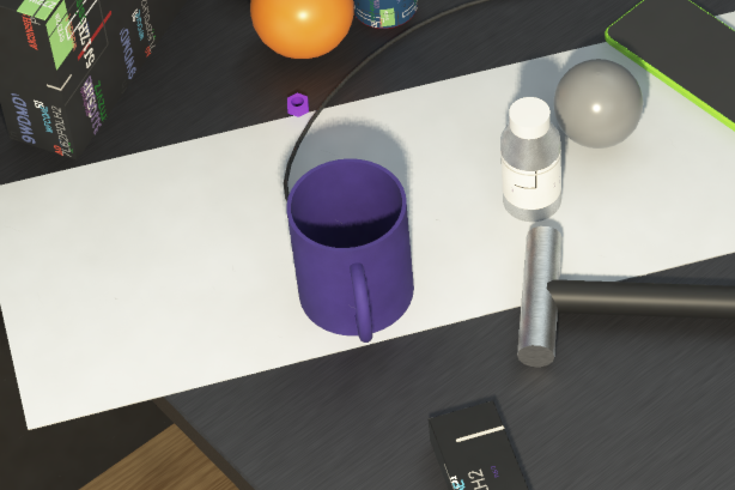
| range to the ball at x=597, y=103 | 203 centimetres |
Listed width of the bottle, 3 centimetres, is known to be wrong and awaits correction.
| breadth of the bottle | 4 centimetres |
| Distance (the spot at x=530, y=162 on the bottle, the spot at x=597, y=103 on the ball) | 8 centimetres |
